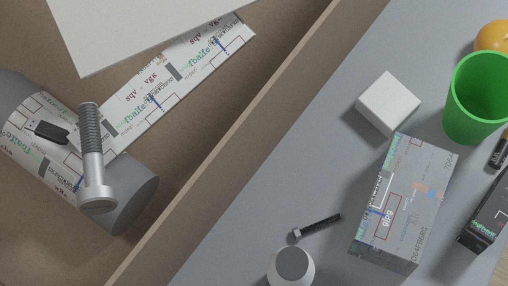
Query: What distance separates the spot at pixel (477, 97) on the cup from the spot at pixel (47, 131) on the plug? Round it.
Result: 45 cm
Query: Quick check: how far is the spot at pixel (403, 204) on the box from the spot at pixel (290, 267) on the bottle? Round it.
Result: 15 cm
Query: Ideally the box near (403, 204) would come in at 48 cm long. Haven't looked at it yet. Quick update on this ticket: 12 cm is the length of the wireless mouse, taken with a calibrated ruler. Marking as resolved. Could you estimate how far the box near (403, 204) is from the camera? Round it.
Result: 97 cm
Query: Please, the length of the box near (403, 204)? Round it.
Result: 14 cm
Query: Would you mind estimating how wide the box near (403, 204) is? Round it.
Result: 7 cm
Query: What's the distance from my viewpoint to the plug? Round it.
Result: 96 cm
